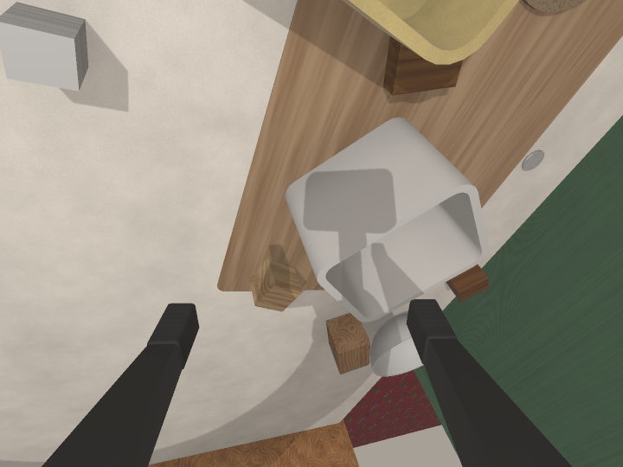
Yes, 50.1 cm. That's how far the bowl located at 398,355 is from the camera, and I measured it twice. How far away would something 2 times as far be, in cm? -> That comes to 100.2 cm.
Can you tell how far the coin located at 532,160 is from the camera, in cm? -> The camera is 32.1 cm from the coin located at 532,160.
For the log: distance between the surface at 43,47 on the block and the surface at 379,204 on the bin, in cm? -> 17.3 cm
